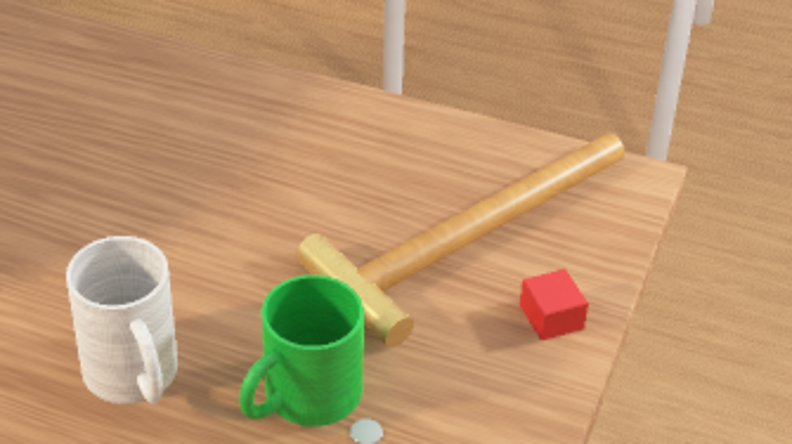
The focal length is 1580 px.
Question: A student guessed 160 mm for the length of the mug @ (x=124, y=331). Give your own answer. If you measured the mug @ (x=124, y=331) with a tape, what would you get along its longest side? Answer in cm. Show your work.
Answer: Distance: about 111.9 cm
Endpoints: (113, 236), (130, 403)
Size in the image = sqrt((130 - 113)^2 + (403 - 236)^2) = 168 px
Actual size = distance * size in the image / focal length = 111.9 * 168 / 1580 = 11.9 cm
